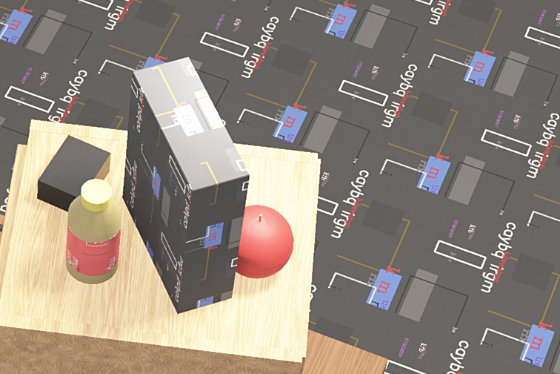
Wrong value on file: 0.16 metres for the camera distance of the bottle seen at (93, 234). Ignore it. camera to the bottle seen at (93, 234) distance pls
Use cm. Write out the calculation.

Real span: about 5.2 cm
Endpoints: (67, 230), (120, 233)
Apparent span = sqrt((120 - 67)^2 + (233 - 230)^2) = 53 px
Focal length: about 2370 px
Distance from the camera = focal length * real span / apparent span = 2370 * 5.2 / 53 = 232.5 cm
